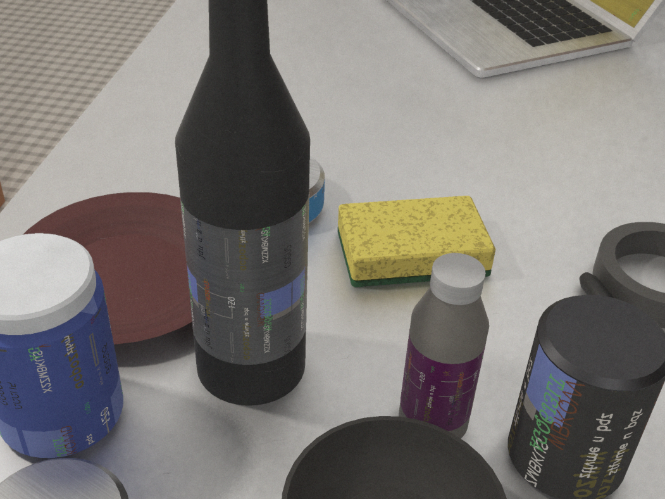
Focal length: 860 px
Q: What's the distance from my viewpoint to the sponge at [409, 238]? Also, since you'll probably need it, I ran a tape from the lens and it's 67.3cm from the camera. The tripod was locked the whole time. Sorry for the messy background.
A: 67.3cm
